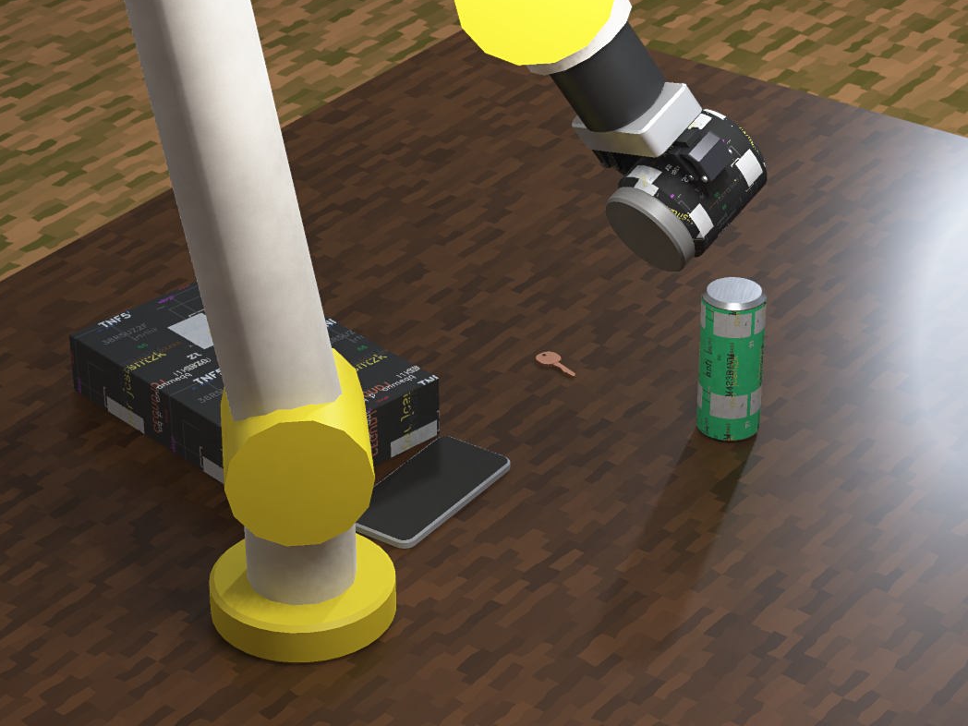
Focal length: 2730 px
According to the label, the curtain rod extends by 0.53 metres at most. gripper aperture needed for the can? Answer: About 0.05 metres
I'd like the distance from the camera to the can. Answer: About 2.25 metres
